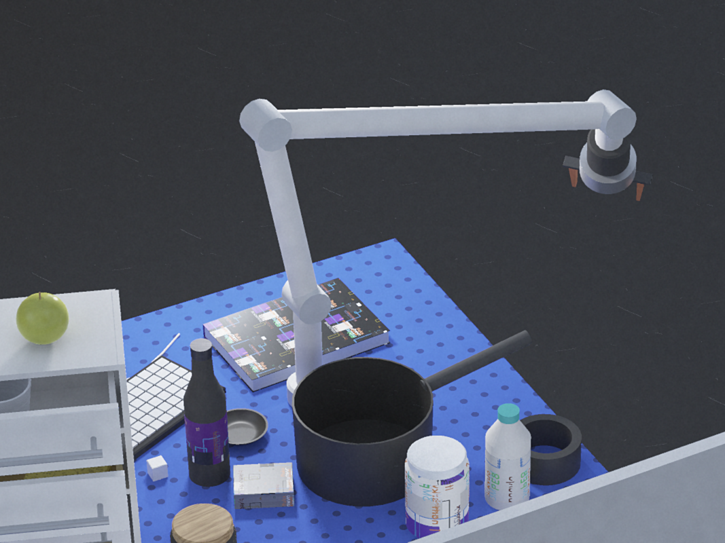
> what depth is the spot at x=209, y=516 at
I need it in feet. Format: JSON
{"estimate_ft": 11.3}
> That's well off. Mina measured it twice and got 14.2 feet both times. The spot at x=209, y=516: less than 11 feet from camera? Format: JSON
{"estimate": false}
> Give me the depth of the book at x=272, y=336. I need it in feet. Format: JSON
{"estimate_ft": 16.3}
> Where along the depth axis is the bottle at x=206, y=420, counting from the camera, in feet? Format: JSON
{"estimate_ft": 15}
